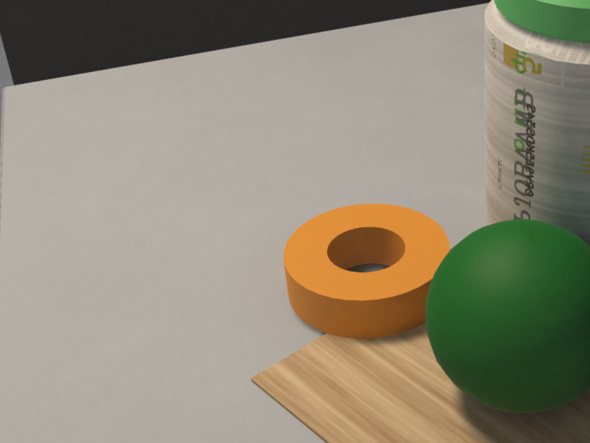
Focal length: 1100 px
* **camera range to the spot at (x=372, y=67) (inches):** 24.8
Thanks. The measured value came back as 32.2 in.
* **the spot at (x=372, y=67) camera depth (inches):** 32.2
